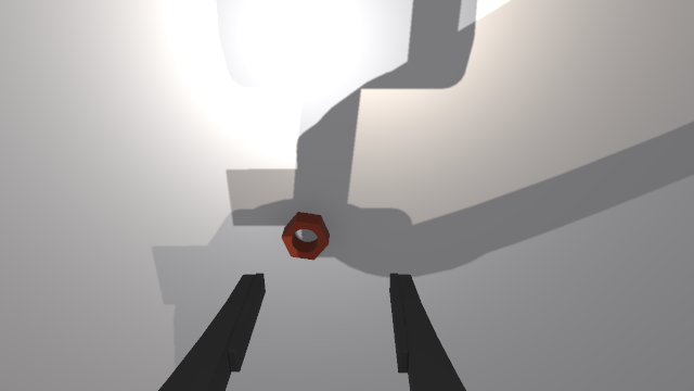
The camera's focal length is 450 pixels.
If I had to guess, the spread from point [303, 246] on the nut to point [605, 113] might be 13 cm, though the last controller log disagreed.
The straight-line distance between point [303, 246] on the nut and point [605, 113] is 12 cm.
